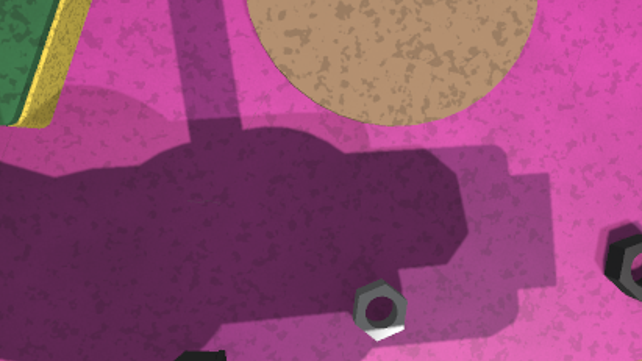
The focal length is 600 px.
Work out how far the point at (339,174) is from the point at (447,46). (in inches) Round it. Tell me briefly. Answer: I get 2 inches.
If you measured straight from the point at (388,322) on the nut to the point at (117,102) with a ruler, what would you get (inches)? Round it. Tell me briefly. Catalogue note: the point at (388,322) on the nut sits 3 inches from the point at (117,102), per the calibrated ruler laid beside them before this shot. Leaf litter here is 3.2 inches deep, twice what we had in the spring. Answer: 3 inches
